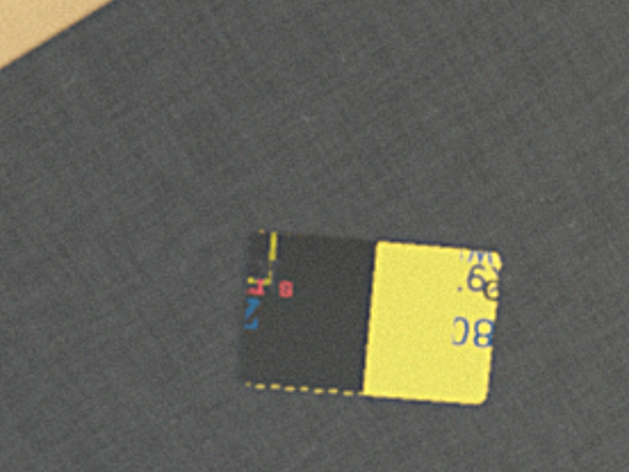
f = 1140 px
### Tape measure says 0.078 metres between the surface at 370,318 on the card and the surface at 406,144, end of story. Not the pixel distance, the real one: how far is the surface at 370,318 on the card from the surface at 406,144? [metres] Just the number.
0.078

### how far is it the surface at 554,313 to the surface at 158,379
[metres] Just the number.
0.179

